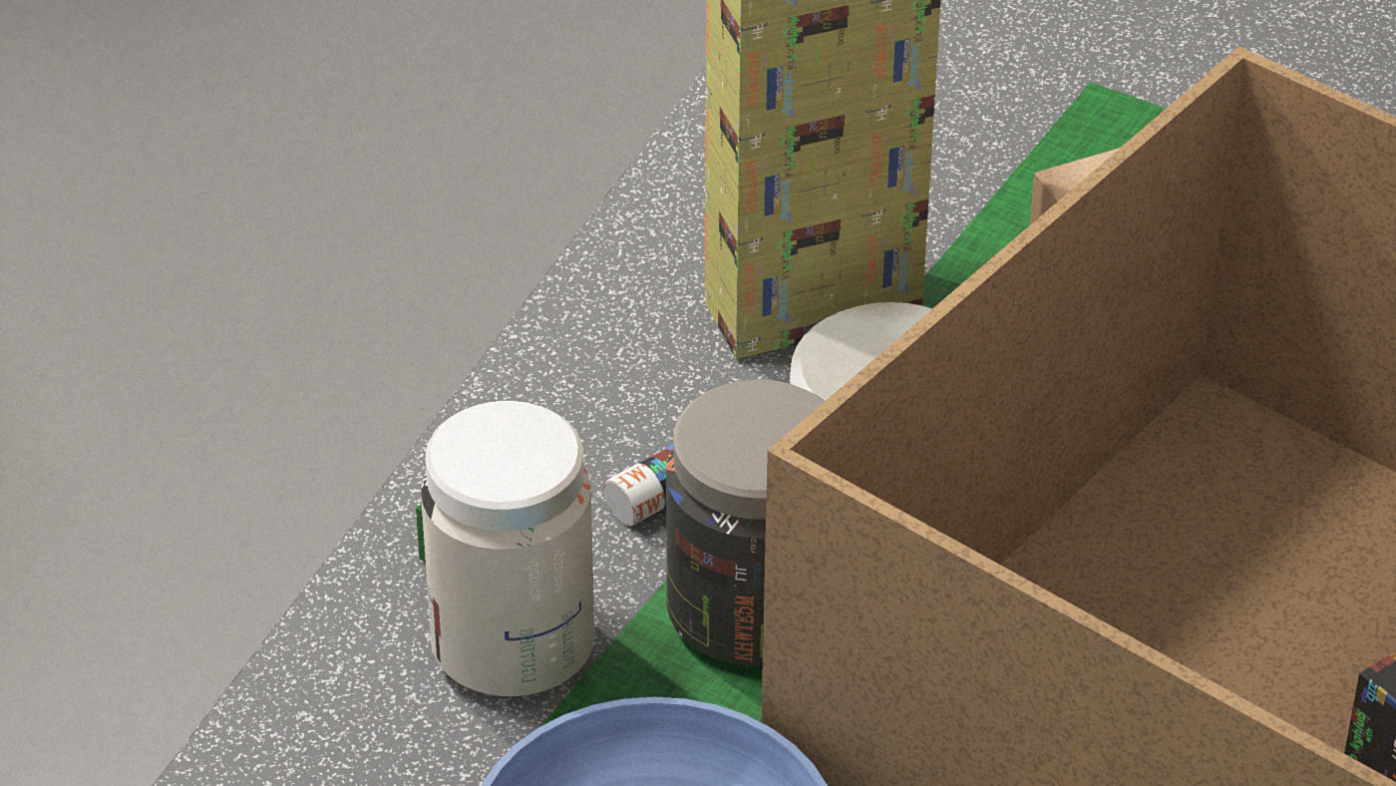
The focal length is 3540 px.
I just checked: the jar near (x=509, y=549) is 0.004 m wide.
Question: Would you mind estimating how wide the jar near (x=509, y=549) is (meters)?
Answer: Roughly 0.06 m. The 0.004 m figure must have the wrong number or unit.

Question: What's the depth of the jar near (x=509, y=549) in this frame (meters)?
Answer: 1.31 m.

